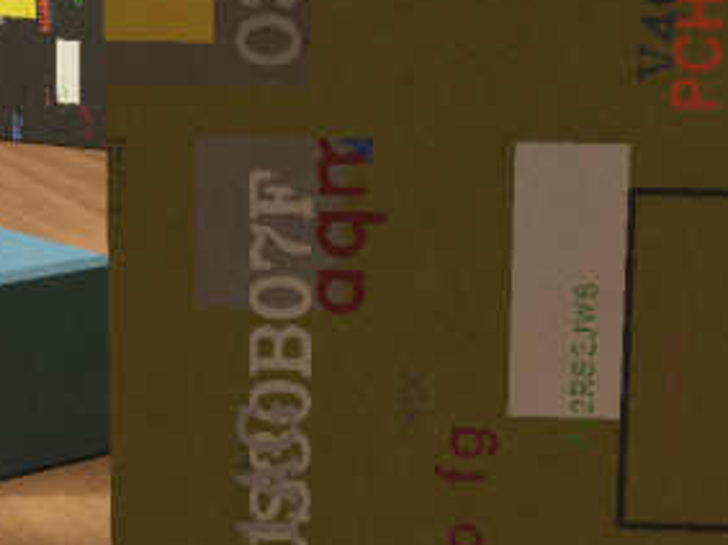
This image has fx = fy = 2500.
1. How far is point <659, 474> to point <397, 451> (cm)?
Approx. 2.2 centimeters.
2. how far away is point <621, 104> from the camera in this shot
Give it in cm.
Approx. 20.6 centimeters.
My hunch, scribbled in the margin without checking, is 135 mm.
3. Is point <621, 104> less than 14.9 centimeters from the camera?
No.
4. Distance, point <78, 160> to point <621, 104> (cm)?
Approx. 44 centimeters.
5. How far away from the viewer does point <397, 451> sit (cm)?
Approx. 21.4 centimeters.
